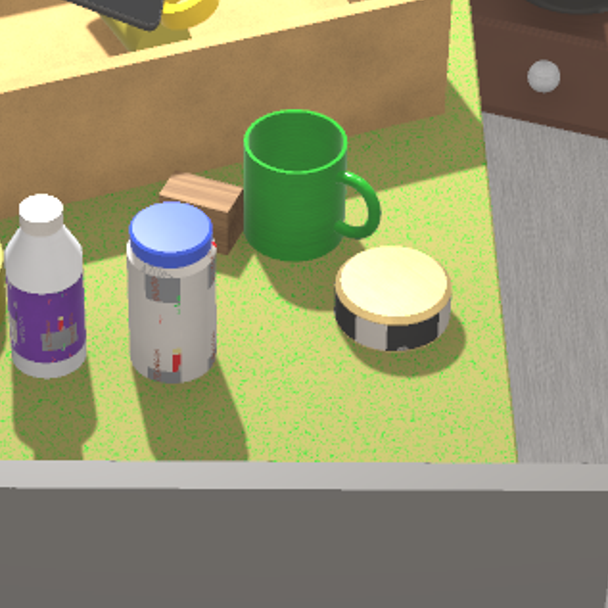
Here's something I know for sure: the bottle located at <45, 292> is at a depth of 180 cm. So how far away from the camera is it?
180 cm
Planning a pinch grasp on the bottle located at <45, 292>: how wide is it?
about 5 cm
